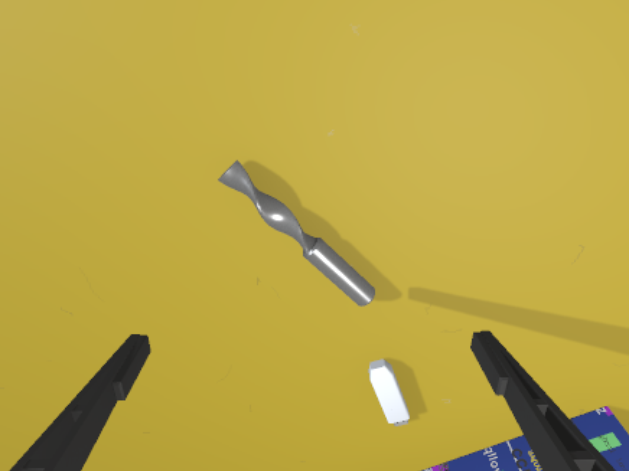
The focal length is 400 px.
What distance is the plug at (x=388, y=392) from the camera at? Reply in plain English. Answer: Looks like 8.3 in.
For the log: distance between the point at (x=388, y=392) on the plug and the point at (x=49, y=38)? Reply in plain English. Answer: roughly 8.4 in
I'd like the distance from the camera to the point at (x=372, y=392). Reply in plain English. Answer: It's roughly 8.8 in from the lens.
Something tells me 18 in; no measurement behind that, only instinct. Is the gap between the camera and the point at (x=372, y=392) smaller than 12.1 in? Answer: yes
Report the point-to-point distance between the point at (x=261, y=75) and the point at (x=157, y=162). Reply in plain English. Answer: 2.2 in or so.
